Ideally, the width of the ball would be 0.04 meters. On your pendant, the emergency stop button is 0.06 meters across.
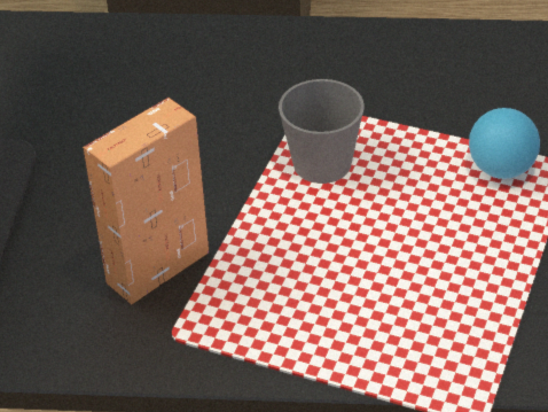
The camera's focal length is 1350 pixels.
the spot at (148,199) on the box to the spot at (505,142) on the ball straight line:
0.35 meters
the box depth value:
1.18 meters
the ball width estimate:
0.07 meters
